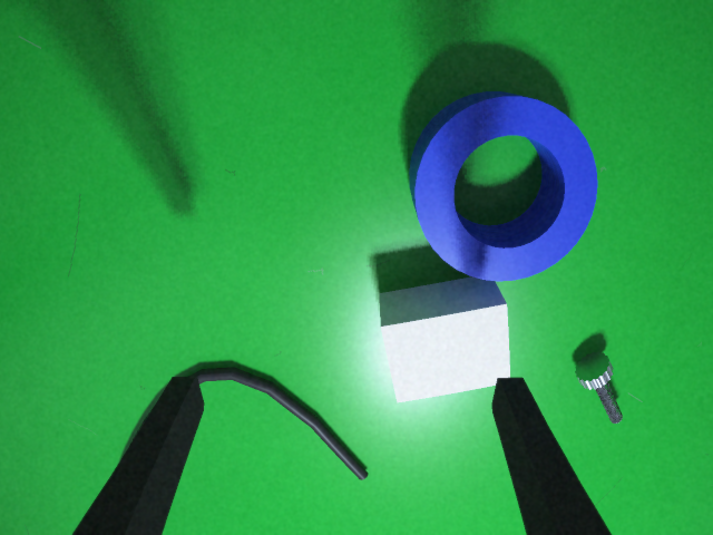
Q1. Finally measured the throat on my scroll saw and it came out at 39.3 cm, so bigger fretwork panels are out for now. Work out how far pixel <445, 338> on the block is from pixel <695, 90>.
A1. 12.1 cm

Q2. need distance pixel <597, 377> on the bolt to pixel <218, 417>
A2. 15 cm

